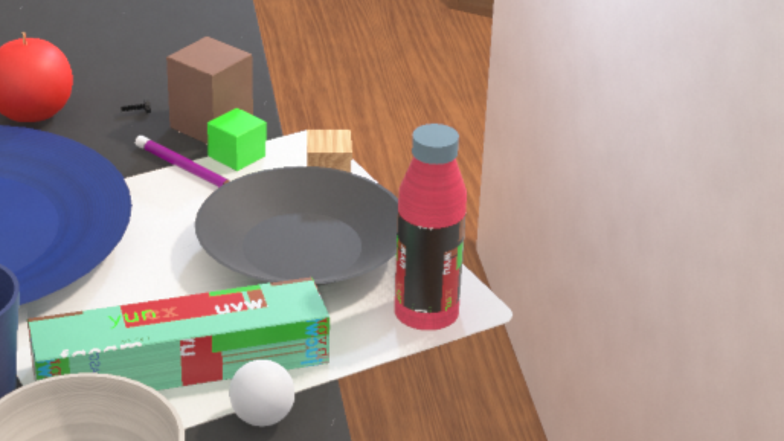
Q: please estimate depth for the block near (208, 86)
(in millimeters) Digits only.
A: 1316
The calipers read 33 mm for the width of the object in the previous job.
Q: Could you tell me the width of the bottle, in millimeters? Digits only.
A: 45
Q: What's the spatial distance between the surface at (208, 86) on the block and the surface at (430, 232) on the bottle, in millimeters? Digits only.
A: 297
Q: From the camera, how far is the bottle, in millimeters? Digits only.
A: 1093
